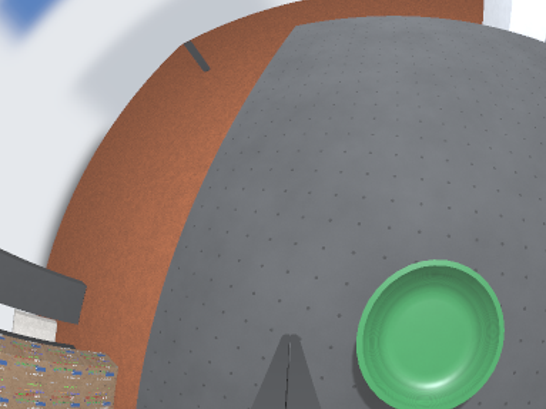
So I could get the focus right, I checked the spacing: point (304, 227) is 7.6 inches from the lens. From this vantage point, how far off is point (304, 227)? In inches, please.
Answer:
7.6 inches
